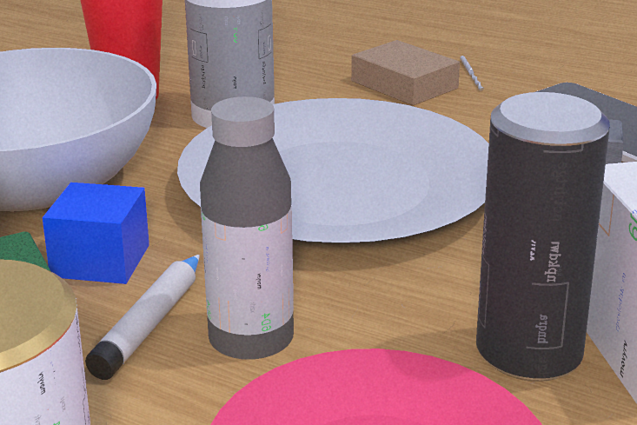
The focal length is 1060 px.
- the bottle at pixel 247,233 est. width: 4.3 cm
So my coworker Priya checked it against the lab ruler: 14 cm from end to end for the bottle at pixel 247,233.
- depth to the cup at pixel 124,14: 83.3 cm
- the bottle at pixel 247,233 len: 14 cm
